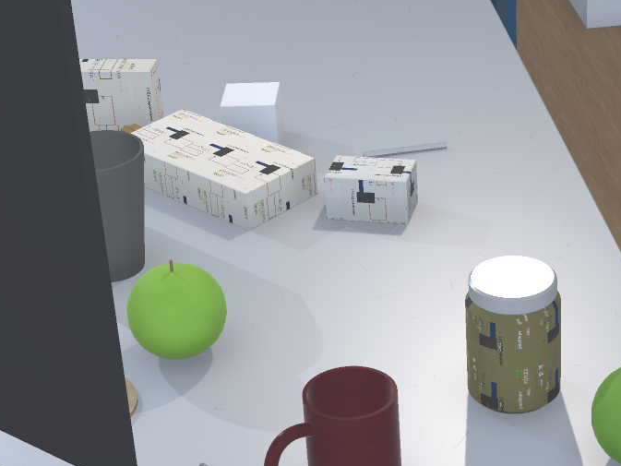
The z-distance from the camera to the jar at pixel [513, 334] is 1.28 m.
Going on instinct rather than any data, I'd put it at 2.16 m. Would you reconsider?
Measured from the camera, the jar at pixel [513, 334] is 1.28 m away.
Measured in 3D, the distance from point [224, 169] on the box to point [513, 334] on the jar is 0.44 m.
